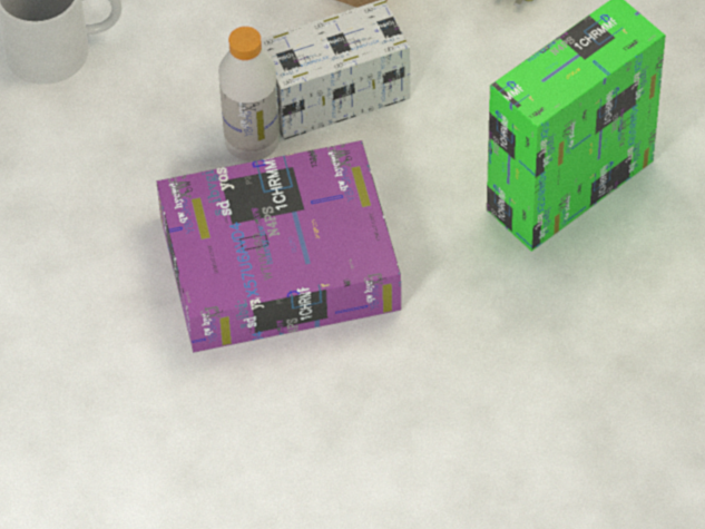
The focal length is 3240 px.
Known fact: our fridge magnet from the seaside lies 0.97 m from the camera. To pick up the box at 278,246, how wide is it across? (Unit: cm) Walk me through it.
Distance ≈ 293.7 cm
Endpoints: (173, 267), (385, 223)
Apparent size = √((385 − 173)² + (267 − 223)²) = 217 px
Actual size = distance × apparent size ÷ focal length = 293.7 × 217 ÷ 3240 = 19.7 cm
